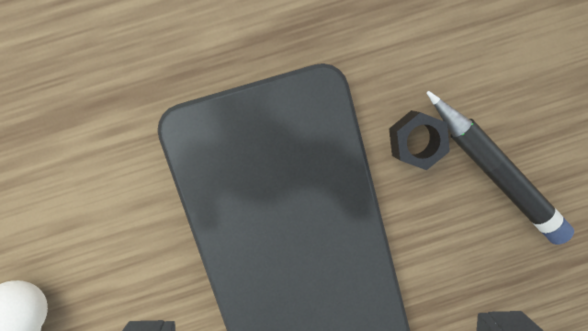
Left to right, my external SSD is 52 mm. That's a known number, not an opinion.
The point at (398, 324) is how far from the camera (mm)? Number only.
179
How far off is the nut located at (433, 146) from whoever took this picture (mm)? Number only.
169
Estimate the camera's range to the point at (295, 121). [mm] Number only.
159
